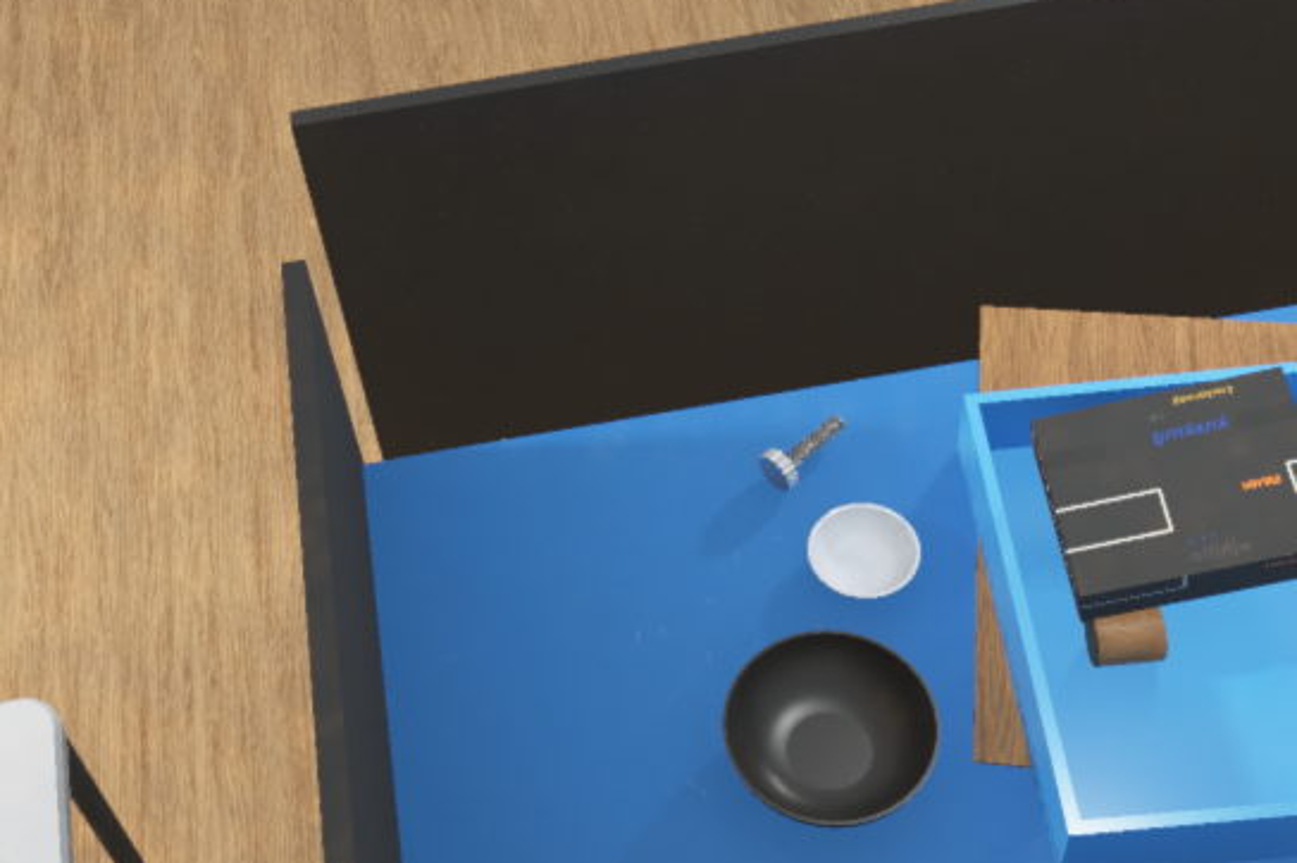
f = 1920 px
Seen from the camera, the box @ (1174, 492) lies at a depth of 1.49 meters.
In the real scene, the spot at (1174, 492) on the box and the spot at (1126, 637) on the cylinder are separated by 0.12 meters, point to point.
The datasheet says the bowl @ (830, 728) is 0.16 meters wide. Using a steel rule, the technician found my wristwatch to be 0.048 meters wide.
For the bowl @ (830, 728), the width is 0.16 meters.
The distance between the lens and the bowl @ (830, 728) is 1.47 meters.
